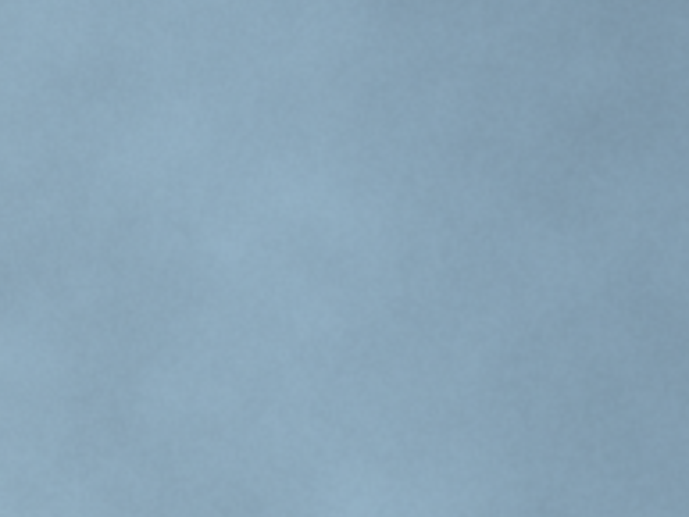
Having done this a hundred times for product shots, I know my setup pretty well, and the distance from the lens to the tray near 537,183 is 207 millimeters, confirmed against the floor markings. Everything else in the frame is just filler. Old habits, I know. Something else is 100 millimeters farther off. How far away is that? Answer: 307 millimeters
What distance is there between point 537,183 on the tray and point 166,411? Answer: Around 64 millimeters
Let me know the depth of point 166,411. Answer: Around 218 millimeters
